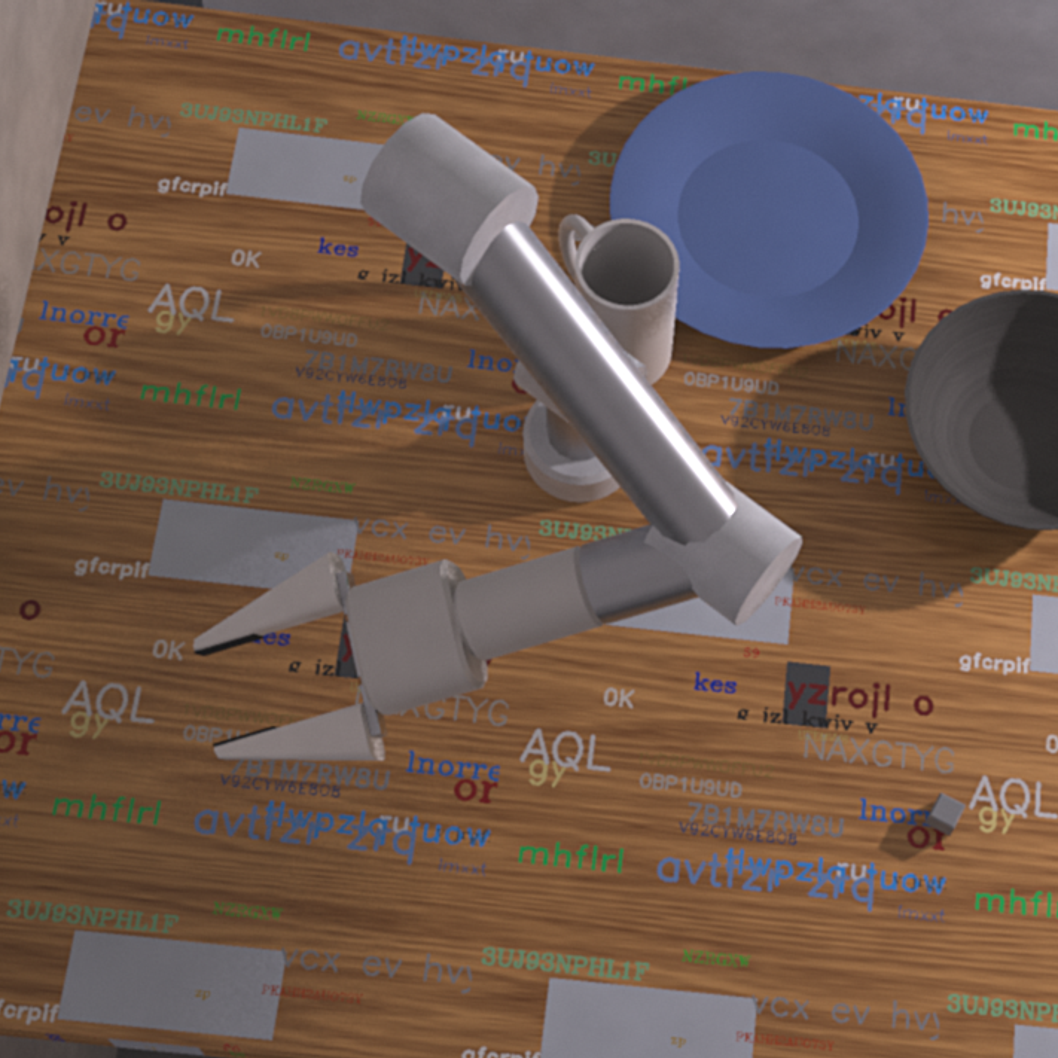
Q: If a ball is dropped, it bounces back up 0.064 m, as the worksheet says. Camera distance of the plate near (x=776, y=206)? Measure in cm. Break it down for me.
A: Real size ≈ 18.5 cm
Endpoints: (679, 268), (892, 129)
Apparent size = √((892 - 679)² + (268 - 129)²) = 254 px
Focal length ≈ 2260 px
Distance = focal length × real size / apparent size = 2260 × 18.5 / 254 = 164.6 cm
